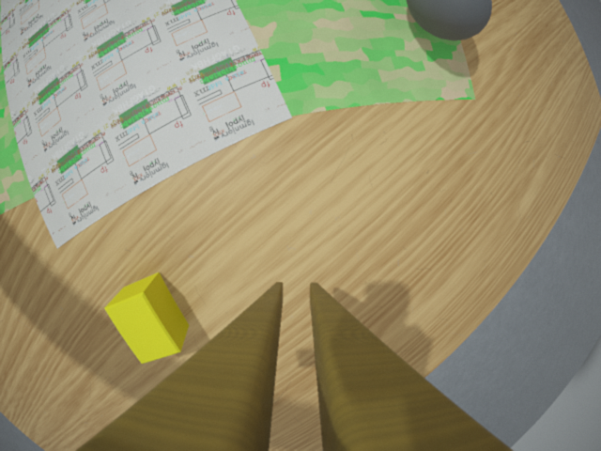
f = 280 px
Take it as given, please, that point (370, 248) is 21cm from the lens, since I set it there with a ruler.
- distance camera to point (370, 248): 21cm
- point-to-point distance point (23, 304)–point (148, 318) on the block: 16.7cm
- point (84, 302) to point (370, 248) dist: 23.9cm
